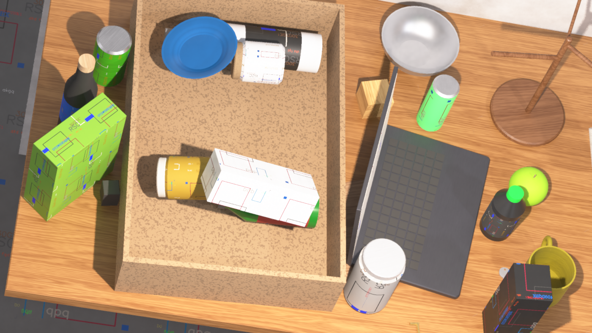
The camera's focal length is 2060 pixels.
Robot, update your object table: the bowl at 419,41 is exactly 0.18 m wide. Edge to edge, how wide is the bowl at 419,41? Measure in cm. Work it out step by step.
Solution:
Physical span ≈ 18.0 cm (from the question)
Answer: 18.0 cm
